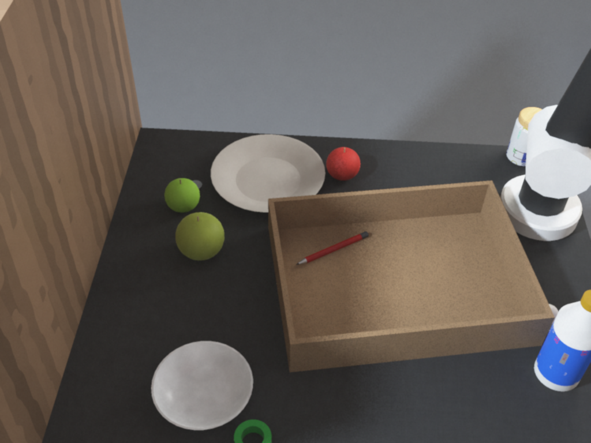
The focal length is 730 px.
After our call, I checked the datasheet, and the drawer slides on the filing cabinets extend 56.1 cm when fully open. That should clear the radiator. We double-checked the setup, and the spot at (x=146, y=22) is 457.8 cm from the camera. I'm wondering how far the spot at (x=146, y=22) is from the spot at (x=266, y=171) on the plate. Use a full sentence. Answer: A straight line from the spot at (x=266, y=171) on the plate to the spot at (x=146, y=22) would be 296.1 cm long.
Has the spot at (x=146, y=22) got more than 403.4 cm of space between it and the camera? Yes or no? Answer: Yes.
